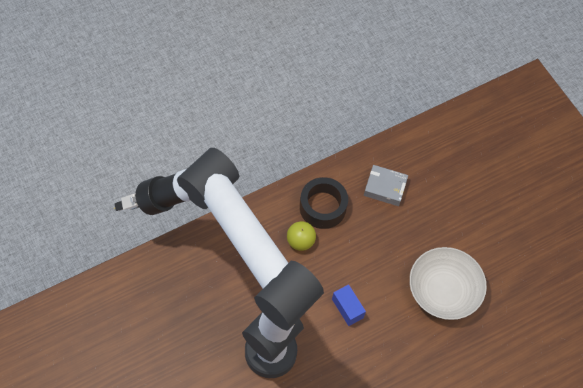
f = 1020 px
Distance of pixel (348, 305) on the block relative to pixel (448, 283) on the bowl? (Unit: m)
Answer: approx 0.24 m
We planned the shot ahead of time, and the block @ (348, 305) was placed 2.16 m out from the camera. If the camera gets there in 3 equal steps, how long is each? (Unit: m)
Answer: That would be 0.72 m.
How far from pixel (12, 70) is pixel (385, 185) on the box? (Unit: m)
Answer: 1.71 m
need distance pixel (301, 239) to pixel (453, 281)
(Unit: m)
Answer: I get 0.35 m.
